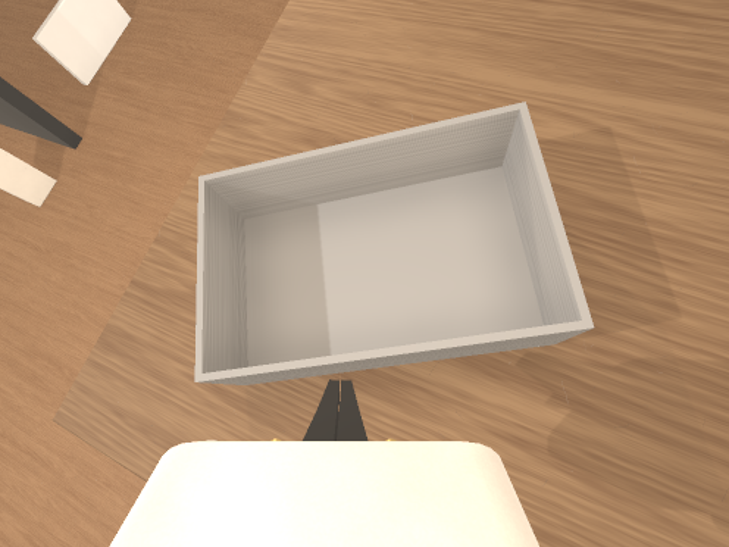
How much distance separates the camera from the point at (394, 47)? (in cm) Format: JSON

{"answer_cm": 33.6}

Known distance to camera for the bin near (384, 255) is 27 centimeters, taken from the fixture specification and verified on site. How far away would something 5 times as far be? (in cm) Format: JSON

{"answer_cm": 135}

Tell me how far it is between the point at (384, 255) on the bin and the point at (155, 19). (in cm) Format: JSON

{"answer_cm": 218.4}

